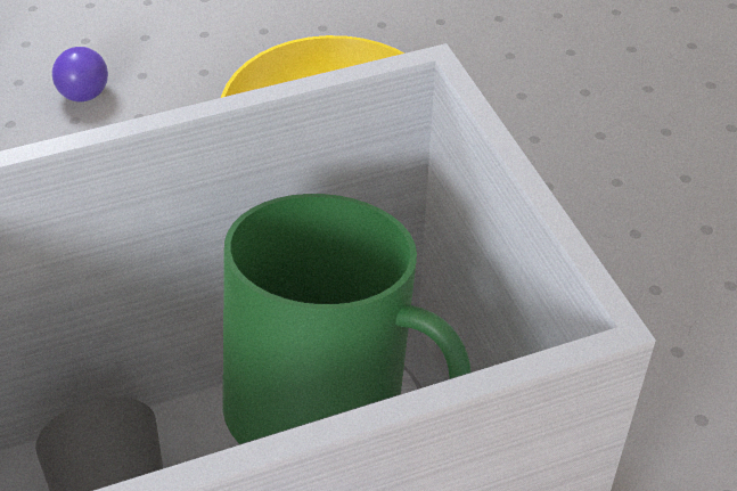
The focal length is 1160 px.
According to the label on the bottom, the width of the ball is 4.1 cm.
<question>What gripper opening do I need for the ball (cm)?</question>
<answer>4.1 cm.</answer>
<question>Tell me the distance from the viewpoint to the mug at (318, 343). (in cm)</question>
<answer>49.3 cm.</answer>
